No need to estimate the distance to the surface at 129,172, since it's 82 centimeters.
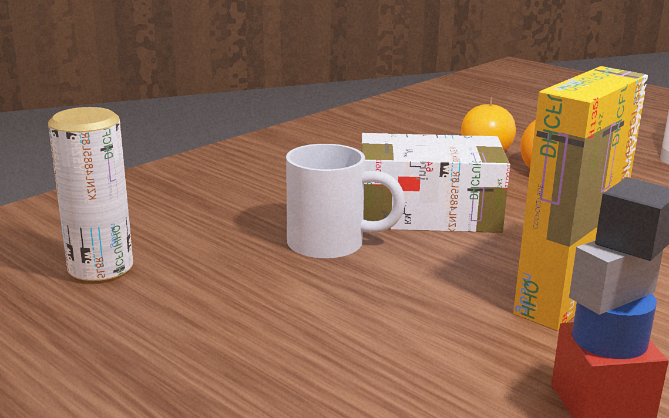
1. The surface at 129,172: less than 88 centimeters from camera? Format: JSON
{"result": true}
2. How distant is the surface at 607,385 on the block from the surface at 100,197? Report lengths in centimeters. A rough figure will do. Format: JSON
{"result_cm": 35}
